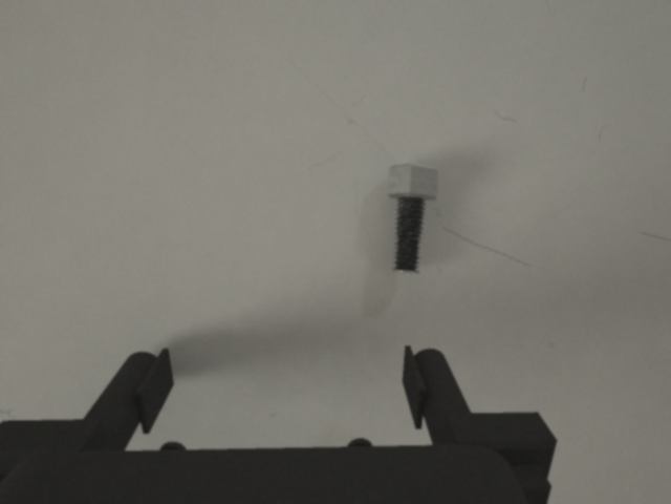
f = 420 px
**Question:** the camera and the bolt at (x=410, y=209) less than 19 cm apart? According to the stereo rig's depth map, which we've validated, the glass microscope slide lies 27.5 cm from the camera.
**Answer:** yes

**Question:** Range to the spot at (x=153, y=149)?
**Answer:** around 12.7 cm

